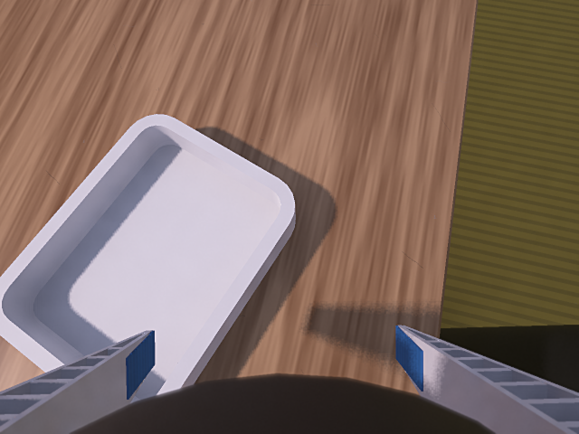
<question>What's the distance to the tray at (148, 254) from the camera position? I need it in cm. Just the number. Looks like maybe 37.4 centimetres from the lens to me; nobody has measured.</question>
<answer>20.7</answer>
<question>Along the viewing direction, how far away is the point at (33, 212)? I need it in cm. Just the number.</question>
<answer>22.1</answer>
